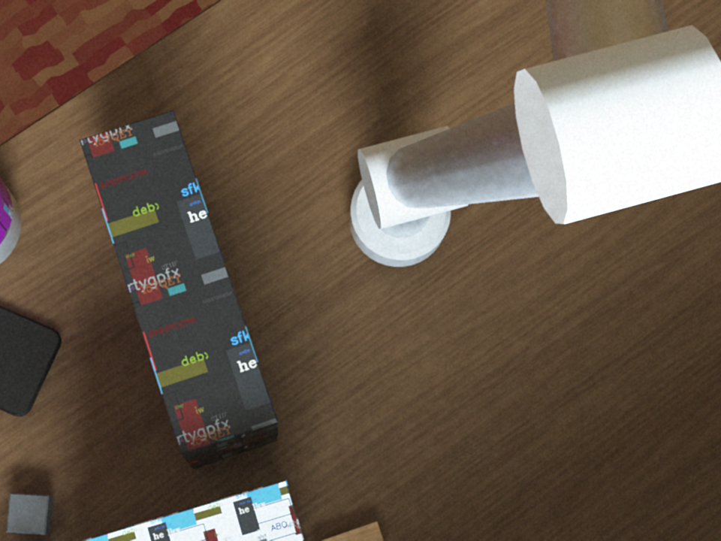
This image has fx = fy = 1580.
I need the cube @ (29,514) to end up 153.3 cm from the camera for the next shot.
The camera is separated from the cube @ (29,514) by 110.9 cm.
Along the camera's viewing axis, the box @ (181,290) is 101 cm out.
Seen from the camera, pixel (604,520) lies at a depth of 115.8 cm.
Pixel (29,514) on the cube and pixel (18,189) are 24.3 cm apart.
